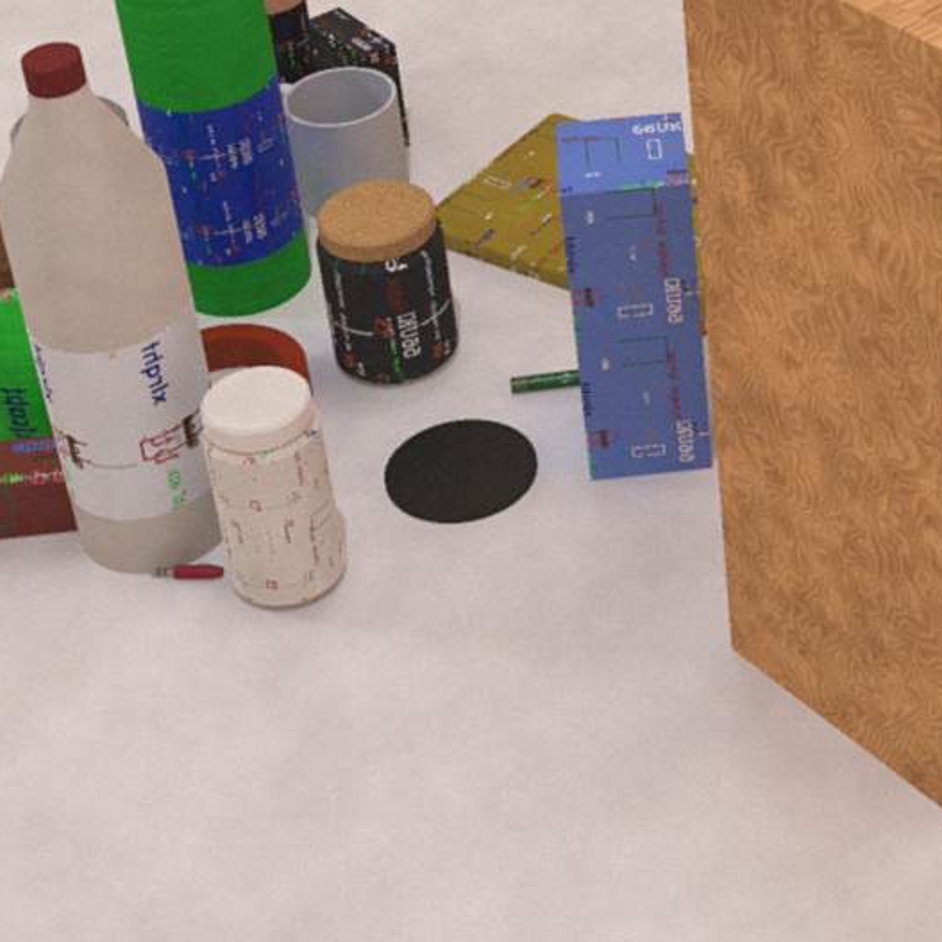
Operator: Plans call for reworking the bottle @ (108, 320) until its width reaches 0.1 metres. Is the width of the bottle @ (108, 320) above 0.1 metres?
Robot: No.
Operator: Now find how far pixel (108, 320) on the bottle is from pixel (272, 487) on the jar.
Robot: Around 0.12 metres.
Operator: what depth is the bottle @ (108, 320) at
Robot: Around 1.31 metres.
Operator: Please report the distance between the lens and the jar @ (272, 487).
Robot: Around 1.33 metres.
